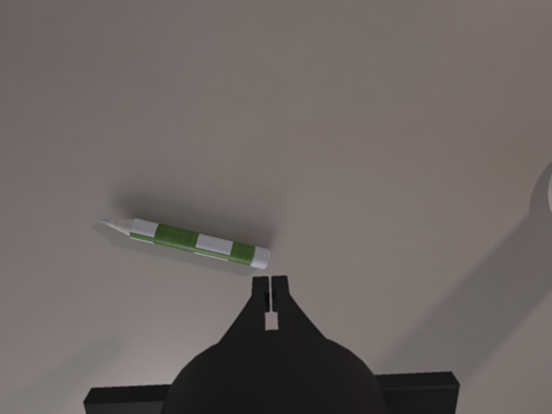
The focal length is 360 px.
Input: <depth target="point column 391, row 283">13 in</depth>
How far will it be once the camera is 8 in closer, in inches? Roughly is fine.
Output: 5
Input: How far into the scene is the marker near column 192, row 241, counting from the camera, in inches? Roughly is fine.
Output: 11
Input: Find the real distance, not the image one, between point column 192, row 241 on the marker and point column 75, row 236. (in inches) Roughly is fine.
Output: 4
